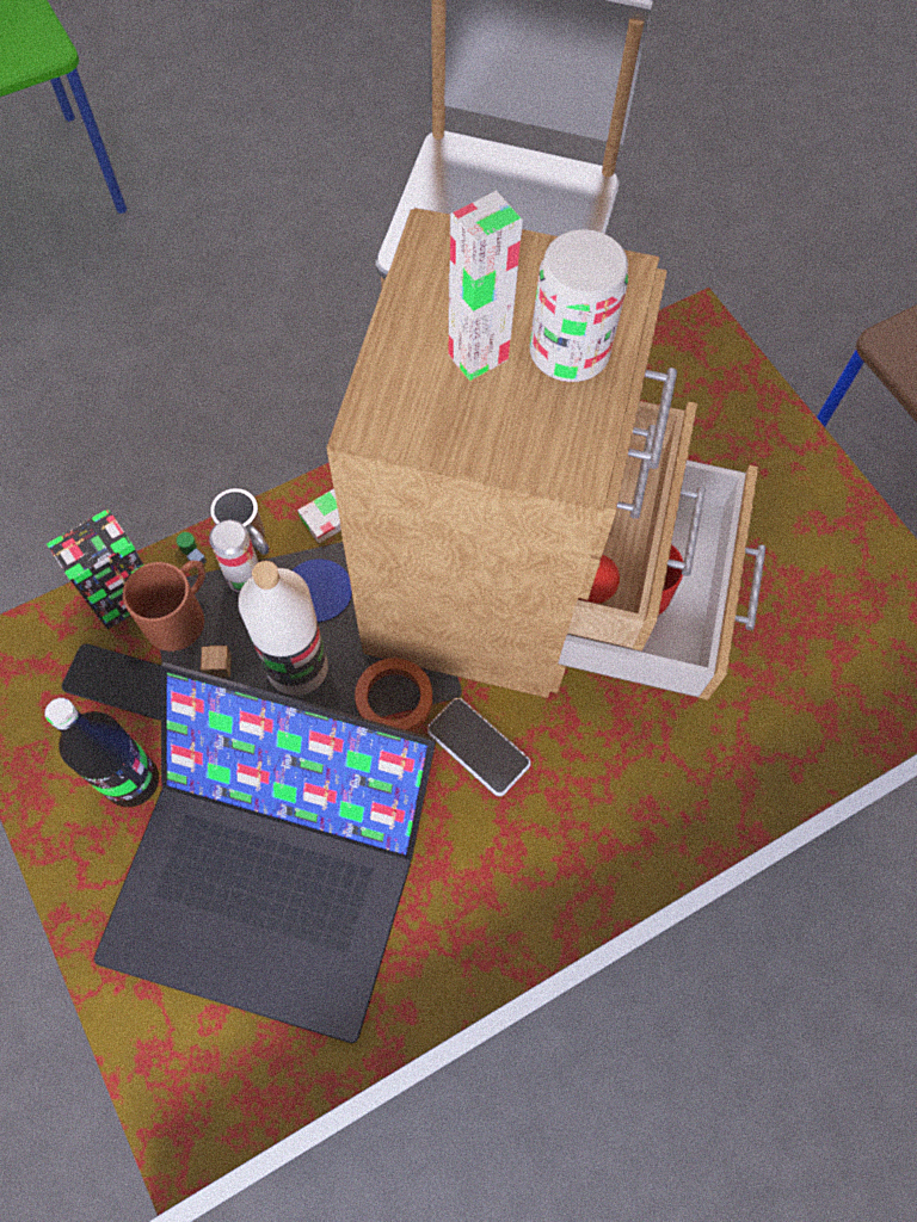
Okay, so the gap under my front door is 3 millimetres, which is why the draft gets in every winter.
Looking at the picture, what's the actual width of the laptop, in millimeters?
approximately 352 millimetres
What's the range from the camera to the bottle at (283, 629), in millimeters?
approximately 1277 millimetres
